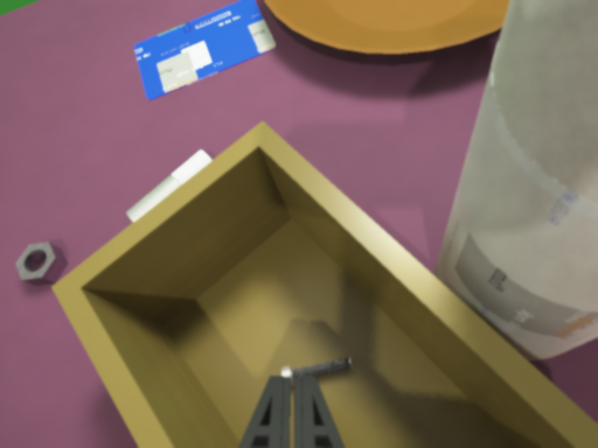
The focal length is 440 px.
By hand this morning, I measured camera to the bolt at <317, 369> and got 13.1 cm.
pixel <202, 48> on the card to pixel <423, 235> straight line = 13.8 cm
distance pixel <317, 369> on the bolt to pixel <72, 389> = 8.5 cm
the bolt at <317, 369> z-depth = 13.1 cm
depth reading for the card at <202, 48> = 20.9 cm
